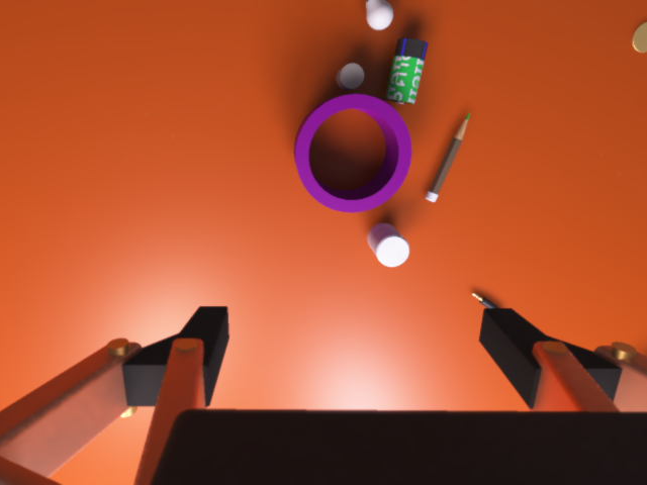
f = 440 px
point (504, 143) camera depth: 16.8 inches
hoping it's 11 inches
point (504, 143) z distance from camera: 16.8 inches
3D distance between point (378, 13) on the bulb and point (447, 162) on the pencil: 5.7 inches
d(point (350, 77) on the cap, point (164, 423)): 13.6 inches
